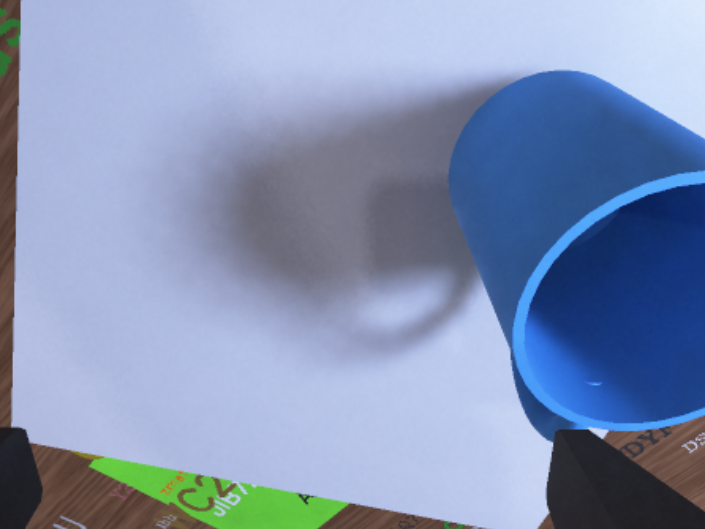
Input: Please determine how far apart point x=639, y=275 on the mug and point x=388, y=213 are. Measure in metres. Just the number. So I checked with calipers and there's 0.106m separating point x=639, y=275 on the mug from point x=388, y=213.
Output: 0.106
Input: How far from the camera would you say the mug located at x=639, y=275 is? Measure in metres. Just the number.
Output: 0.234
